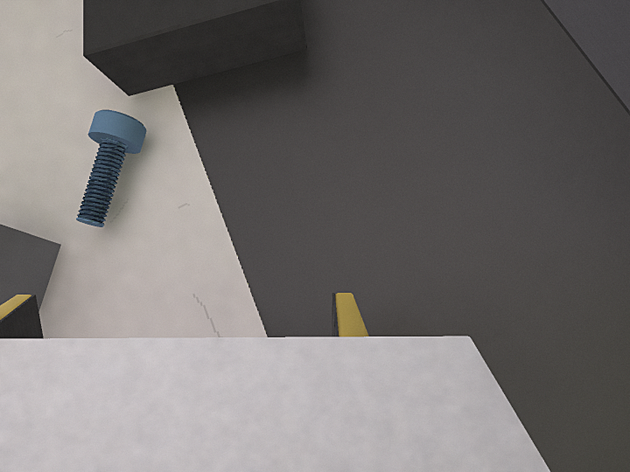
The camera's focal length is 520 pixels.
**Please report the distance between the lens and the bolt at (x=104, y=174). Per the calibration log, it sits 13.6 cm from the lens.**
13.6 cm

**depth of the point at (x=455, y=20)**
13.5 cm

